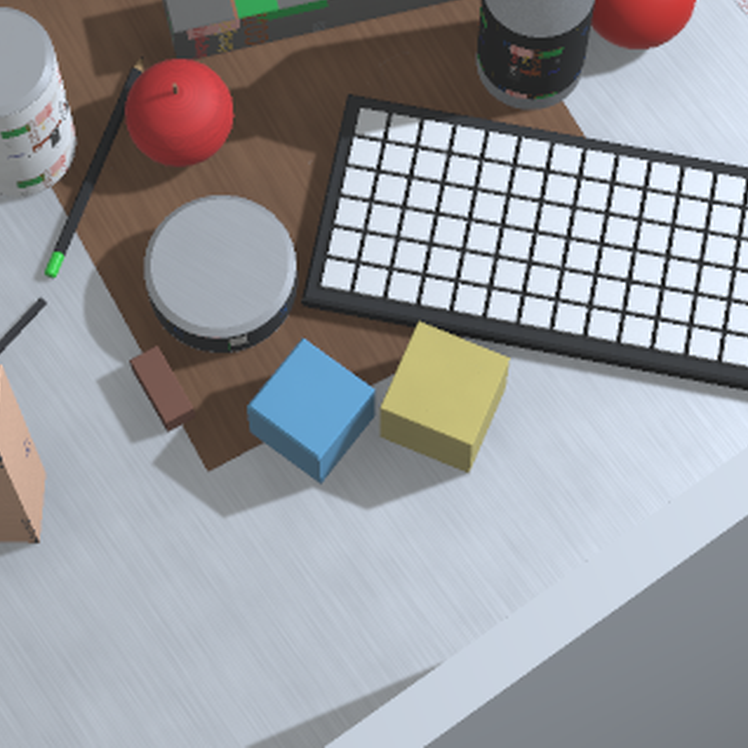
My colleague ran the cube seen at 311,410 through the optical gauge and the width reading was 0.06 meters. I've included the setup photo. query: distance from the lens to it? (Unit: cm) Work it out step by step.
Real span ≈ 6.0 cm, as given
Edges: (270, 379), (353, 441)
Span in pixels = √((353 - 270)² + (441 - 379)²) = 104 px
Focal length ≈ 2710 px
Distance = focal length · real span / span in pixels = 2710 · 6.0 / 104 = 156.3 cm
